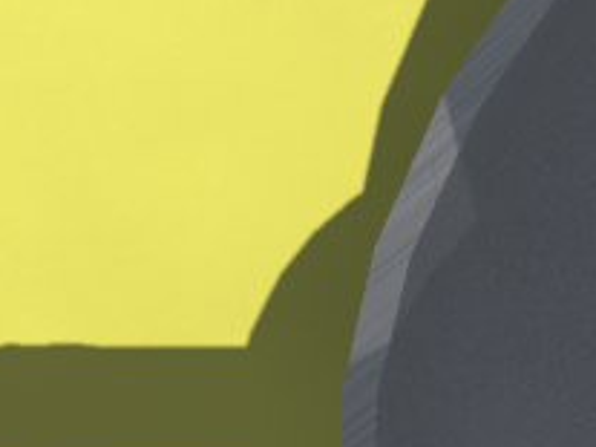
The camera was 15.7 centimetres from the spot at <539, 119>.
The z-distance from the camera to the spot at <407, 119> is 19 centimetres.
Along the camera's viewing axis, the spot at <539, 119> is 15.7 centimetres out.
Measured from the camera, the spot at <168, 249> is 20.1 centimetres away.
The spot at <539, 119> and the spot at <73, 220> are 7.5 centimetres apart.
